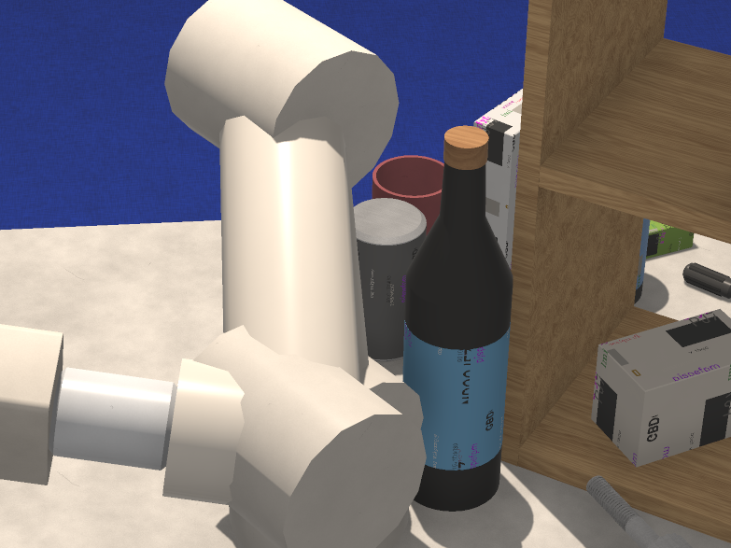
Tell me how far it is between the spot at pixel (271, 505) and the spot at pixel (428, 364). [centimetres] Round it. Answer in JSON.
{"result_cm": 37}
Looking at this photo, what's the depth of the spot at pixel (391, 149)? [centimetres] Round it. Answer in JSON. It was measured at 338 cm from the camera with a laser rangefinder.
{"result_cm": 338}
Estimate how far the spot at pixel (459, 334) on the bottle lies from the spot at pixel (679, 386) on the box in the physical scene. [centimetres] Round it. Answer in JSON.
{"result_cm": 19}
